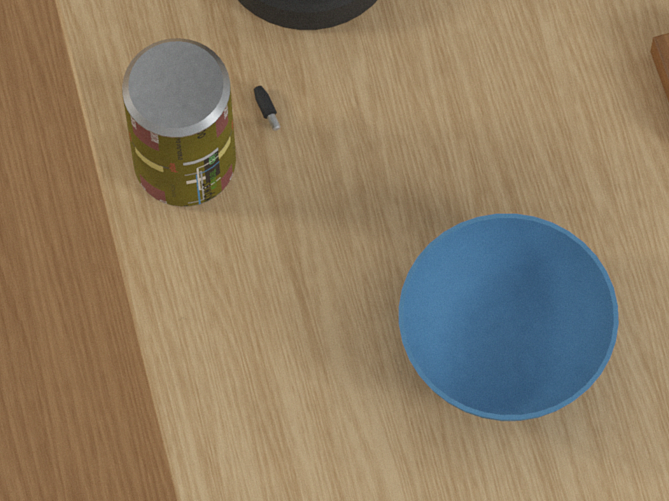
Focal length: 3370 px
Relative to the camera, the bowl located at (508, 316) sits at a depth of 2.12 m.
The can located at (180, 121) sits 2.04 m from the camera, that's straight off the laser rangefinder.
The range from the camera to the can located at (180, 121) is 2.04 m.
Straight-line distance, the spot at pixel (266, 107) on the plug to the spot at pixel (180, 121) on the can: 0.14 m.
